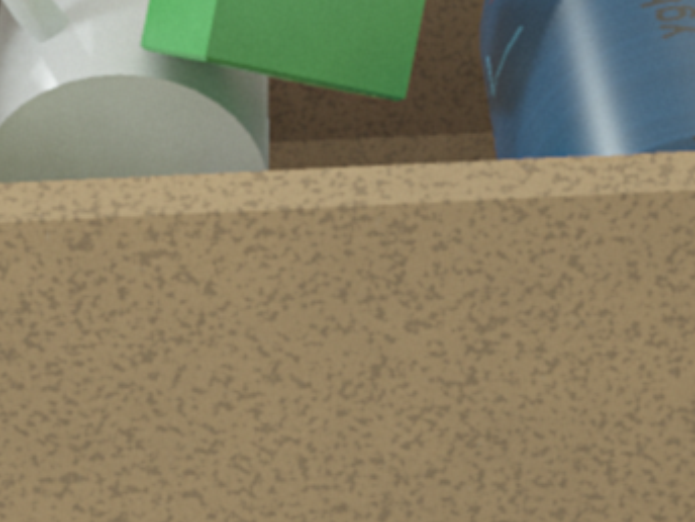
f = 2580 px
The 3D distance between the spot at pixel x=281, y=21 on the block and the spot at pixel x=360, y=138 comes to 7.7 inches.
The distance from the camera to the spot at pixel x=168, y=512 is 20.3 inches.
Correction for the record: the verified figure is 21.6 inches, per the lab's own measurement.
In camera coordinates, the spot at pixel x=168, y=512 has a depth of 21.6 inches.
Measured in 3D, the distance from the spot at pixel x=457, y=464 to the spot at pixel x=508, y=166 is 2.8 inches.
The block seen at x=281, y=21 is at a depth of 24 inches.
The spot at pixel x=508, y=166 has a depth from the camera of 20 inches.
